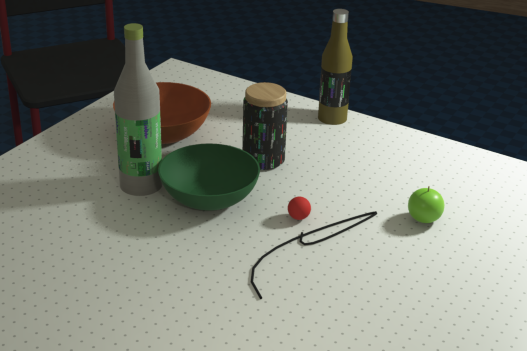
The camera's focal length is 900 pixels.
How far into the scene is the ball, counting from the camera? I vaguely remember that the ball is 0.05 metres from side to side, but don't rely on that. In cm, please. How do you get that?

Physical size ≈ 3.8 cm
Edge pixels: (291, 216), (307, 200)
Size in the image = sqrt((307 - 291)^2 + (216 - 200)^2) = 23 px
Distance = focal length * physical size / size in the image = 900 * 3.8 / 23 = 148.7 cm
